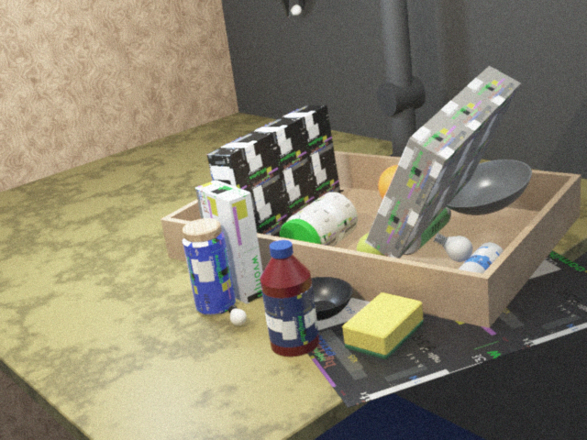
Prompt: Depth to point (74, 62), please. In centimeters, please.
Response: approx. 192.5 cm

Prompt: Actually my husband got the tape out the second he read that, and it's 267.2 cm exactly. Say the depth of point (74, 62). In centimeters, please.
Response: 267.2 cm

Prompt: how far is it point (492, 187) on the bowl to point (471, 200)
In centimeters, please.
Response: approx. 6.2 cm

